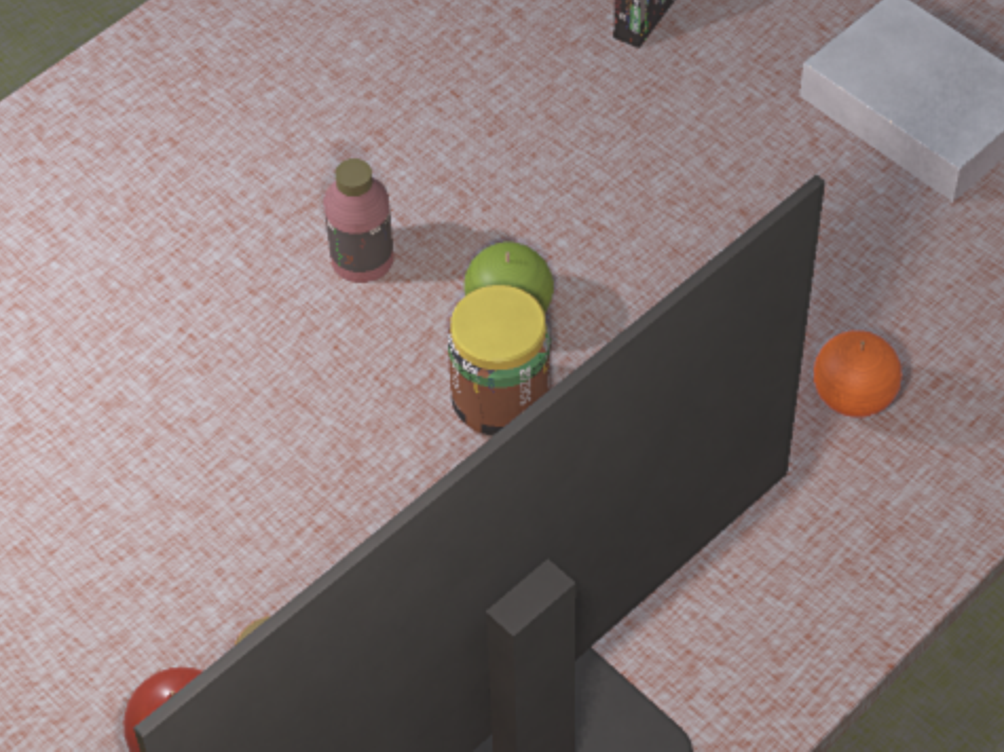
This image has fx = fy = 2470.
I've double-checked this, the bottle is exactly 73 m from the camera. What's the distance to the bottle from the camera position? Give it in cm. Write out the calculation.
73 m can't be right, so I'll go by the picture.
True span: about 5.2 cm
Edges: (326, 224), (389, 217)
Apparent span = sqrt((389 - 326)^2 + (224 - 217)^2) = 63 px
Distance from the camera = focal length * true span / apparent span = 2470 * 5.2 / 63 = 203.9 cm
